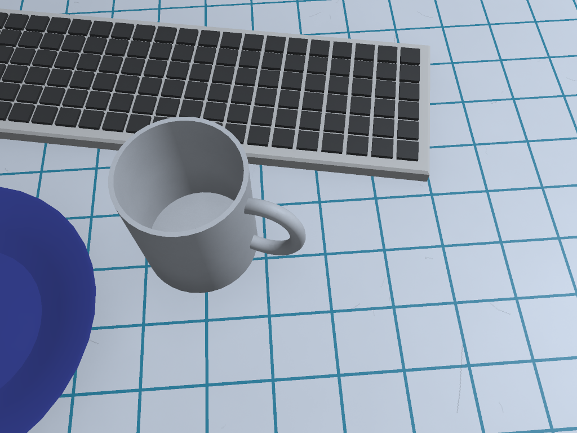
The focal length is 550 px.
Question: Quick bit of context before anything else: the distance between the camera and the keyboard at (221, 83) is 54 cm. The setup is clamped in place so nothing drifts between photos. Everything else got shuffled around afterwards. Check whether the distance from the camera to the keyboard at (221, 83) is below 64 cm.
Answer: yes

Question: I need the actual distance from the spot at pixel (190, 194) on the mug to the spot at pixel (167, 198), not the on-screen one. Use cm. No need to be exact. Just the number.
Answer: 2

